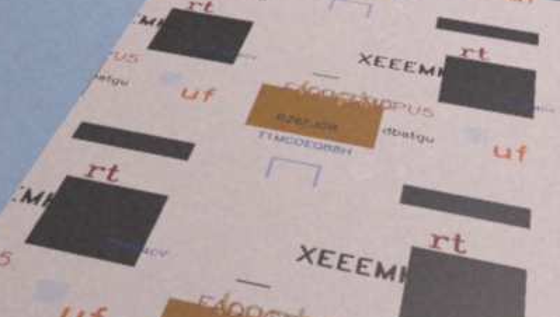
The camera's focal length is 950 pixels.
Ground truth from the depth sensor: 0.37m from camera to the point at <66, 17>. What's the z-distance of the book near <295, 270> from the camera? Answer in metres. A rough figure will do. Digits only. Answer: 0.24
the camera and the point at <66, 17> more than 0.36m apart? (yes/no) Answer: Yes
